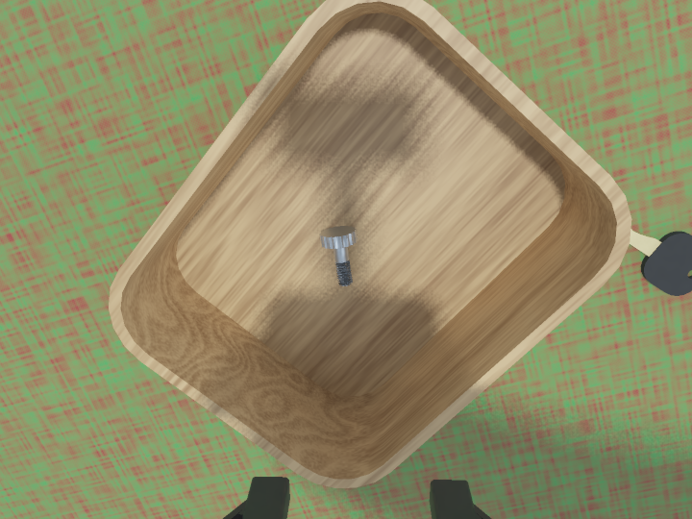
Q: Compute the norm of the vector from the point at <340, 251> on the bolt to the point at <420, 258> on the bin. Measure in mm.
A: 34 mm
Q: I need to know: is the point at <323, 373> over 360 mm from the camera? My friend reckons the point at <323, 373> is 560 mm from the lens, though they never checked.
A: no
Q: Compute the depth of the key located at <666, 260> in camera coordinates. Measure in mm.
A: 226 mm
